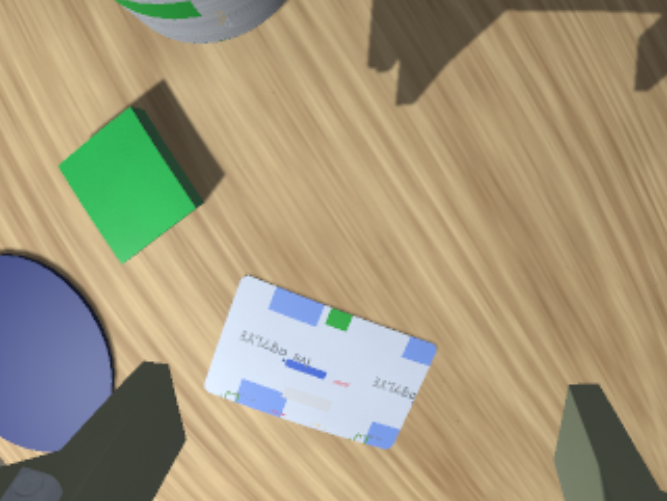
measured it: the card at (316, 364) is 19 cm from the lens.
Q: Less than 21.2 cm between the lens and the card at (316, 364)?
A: Yes.
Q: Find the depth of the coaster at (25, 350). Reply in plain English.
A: 18 cm from the camera.
